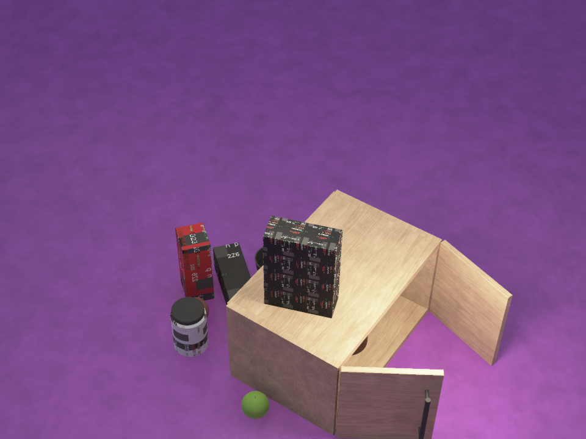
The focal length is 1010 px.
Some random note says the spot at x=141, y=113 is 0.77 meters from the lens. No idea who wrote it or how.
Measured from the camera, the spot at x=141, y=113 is 2.99 meters away.
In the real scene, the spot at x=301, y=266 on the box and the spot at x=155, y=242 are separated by 0.69 meters, point to point.
